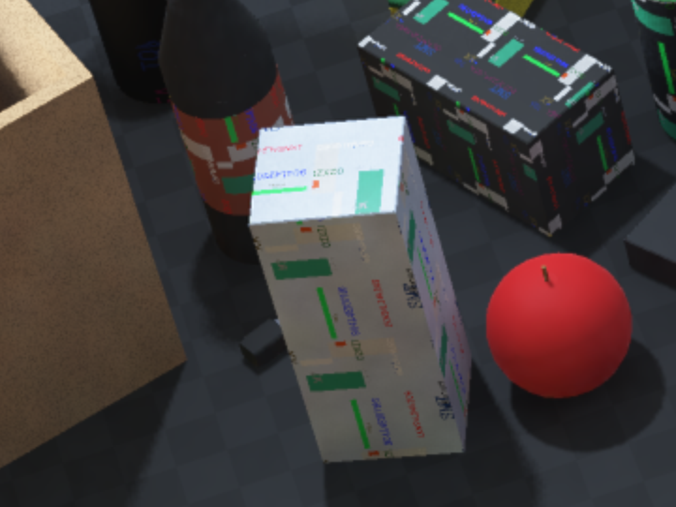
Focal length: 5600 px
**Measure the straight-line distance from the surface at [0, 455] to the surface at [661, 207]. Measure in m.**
The distance is about 0.38 metres.

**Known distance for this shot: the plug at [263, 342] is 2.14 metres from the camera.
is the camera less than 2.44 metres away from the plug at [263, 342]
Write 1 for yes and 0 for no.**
1

